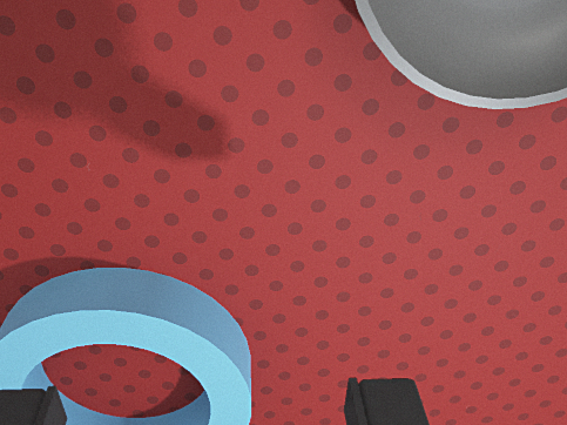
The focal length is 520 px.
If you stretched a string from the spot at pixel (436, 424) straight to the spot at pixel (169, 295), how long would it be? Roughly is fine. about 0.16 m
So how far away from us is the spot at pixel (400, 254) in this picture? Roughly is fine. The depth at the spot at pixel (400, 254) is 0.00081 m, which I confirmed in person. Roughly 0.2 m. The 0.00081 m figure must have the wrong number or unit.
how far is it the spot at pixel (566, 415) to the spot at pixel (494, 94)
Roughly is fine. about 0.19 m
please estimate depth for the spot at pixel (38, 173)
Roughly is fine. about 0.18 m
